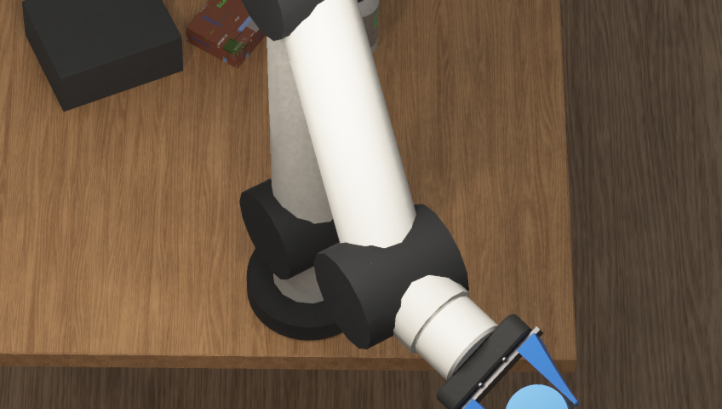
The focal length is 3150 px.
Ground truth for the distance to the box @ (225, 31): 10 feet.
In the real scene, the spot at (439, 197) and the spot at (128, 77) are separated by 1 foot, point to point.
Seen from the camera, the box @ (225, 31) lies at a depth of 10 feet.
